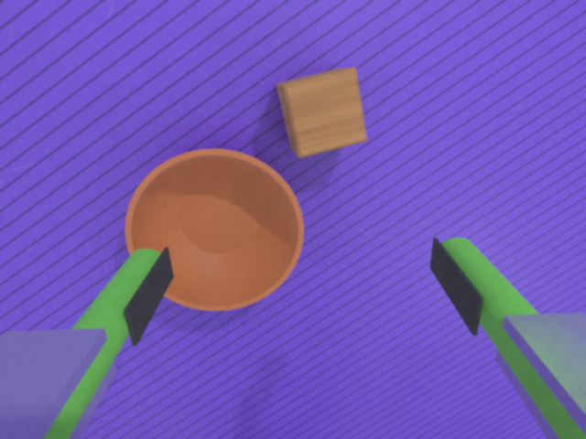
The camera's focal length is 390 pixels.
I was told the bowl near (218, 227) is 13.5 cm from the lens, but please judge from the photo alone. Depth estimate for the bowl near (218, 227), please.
About 23.2 cm
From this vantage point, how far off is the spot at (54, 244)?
About 22.6 cm
